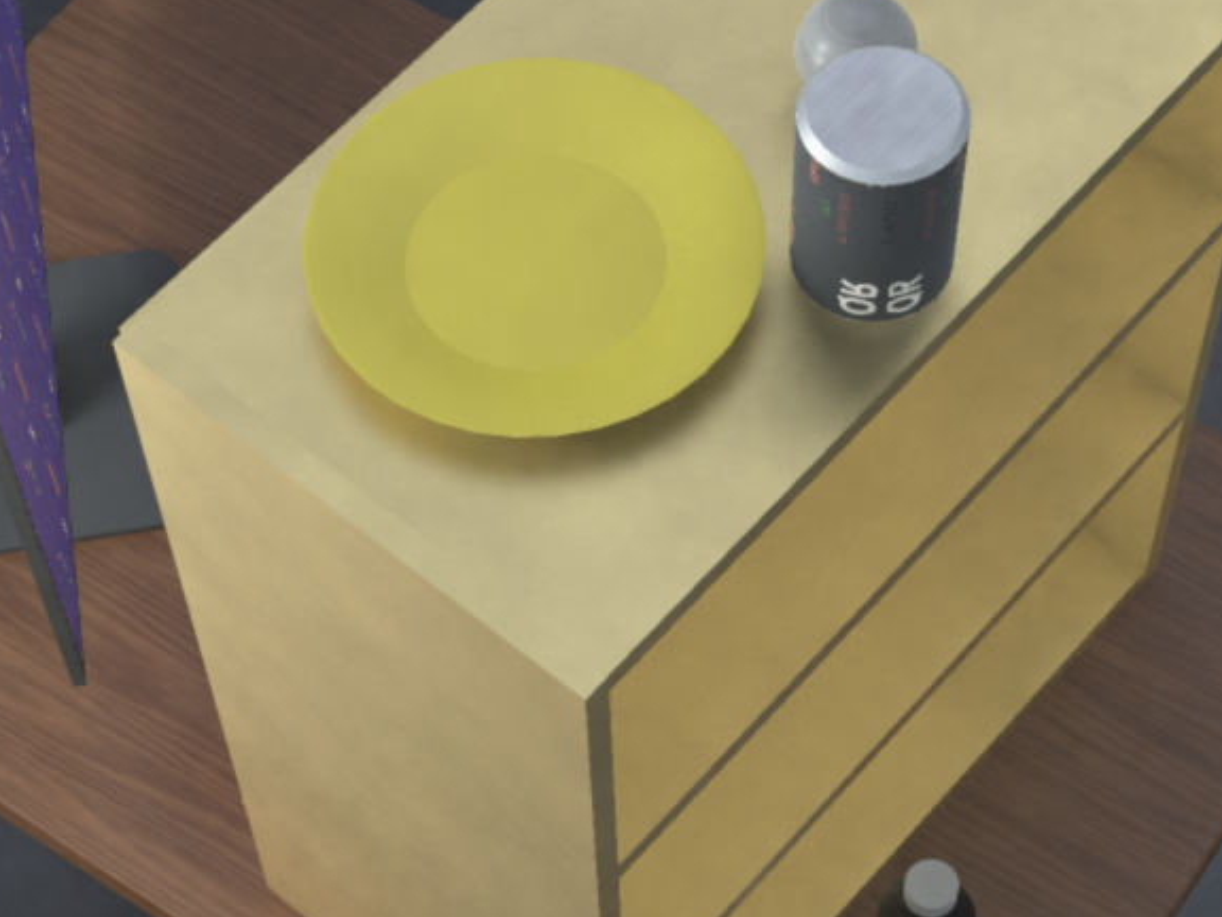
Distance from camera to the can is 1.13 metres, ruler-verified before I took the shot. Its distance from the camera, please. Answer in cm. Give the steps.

Depth = 113.0 cm (given)
Answer: 113.0 cm
